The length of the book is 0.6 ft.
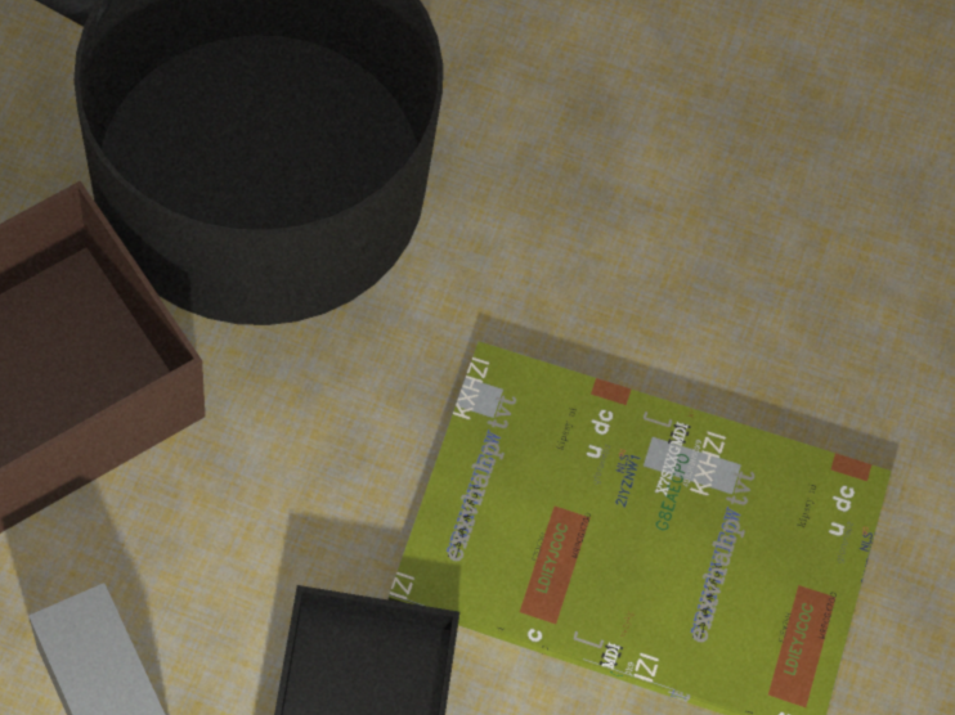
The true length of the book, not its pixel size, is 0.6 ft.
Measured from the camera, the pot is 3.8 ft away.
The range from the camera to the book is 3.5 ft.
